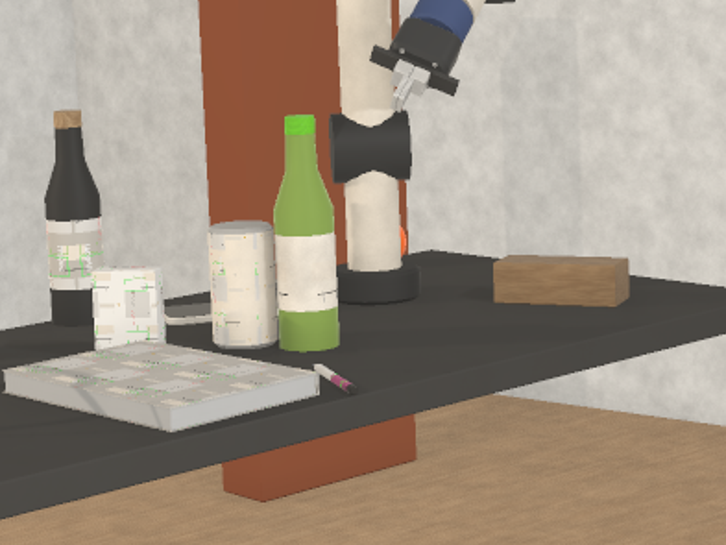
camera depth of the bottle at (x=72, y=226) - 7.2 feet
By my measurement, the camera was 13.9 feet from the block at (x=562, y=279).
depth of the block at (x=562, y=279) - 13.9 feet
